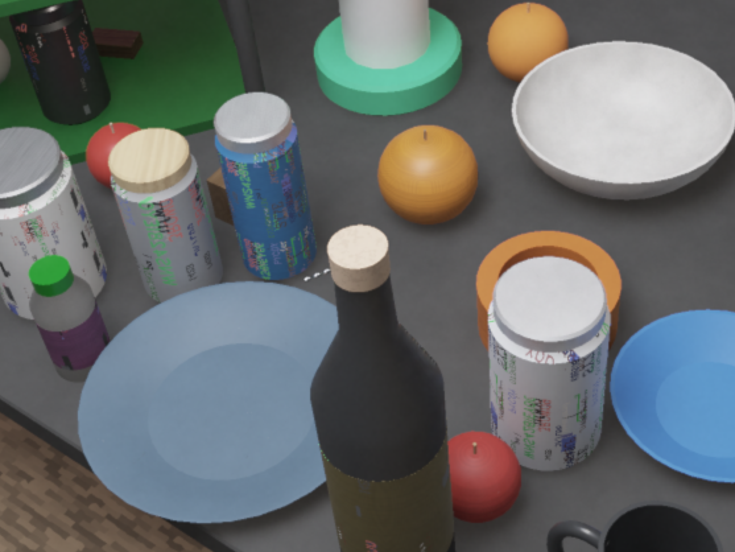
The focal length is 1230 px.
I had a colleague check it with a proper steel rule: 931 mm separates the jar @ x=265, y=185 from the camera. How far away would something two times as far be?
That comes to 1862 mm.
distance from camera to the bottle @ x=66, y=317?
The camera is 907 mm from the bottle @ x=66, y=317.
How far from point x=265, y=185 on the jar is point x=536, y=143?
It comes to 269 mm.
